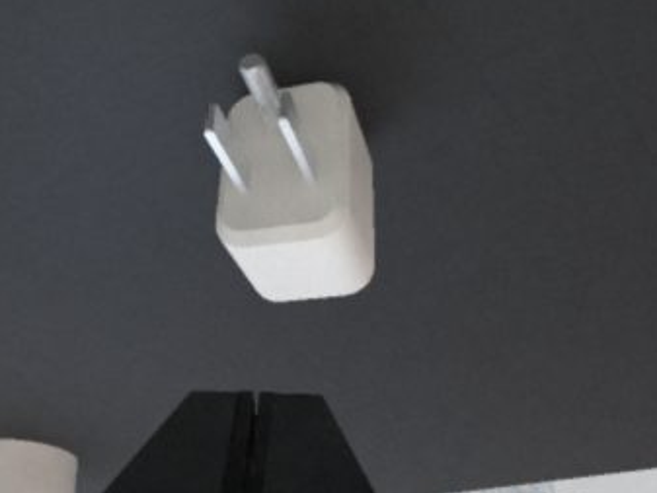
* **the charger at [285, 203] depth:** 14 centimeters.
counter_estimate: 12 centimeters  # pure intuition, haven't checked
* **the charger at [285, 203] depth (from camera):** 14 centimeters.
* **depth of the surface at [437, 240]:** 21 centimeters.
